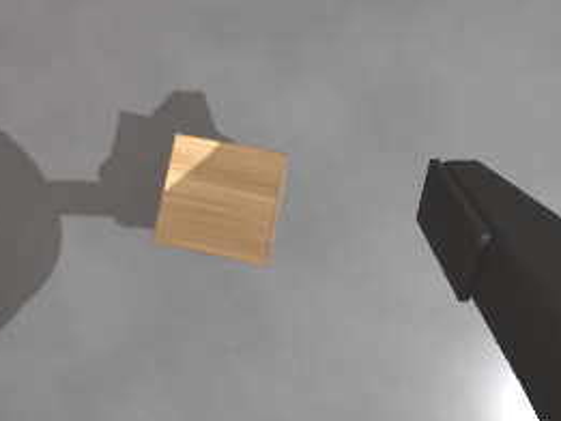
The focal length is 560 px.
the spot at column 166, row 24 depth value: 8 in
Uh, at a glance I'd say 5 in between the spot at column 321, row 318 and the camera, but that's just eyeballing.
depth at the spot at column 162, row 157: 8 in
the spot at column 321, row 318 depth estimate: 8 in
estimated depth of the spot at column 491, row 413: 8 in
